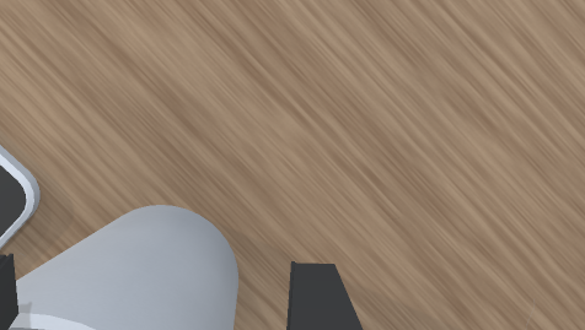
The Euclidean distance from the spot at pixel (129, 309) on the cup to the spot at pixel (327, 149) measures 10.6 cm.
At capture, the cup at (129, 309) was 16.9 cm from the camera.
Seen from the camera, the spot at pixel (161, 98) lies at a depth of 25.9 cm.
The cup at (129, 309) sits 16.9 cm from the camera.
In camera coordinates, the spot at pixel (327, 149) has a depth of 25.9 cm.
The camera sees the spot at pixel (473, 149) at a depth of 25.5 cm.
